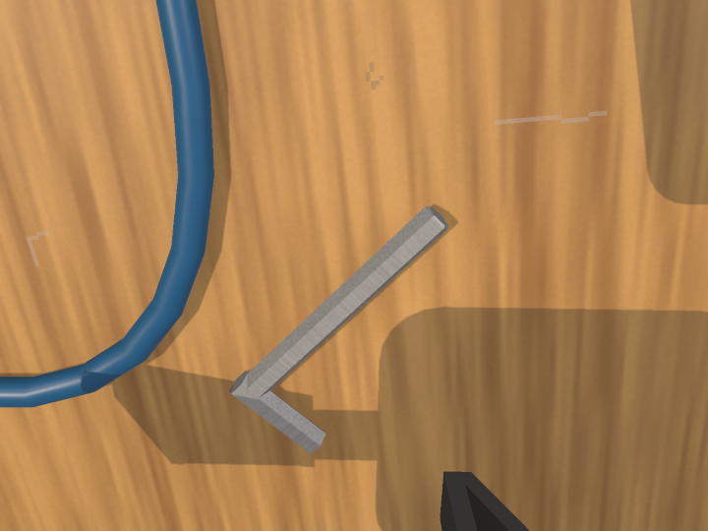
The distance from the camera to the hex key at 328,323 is 11.9cm.
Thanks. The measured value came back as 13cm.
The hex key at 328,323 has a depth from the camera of 13cm.
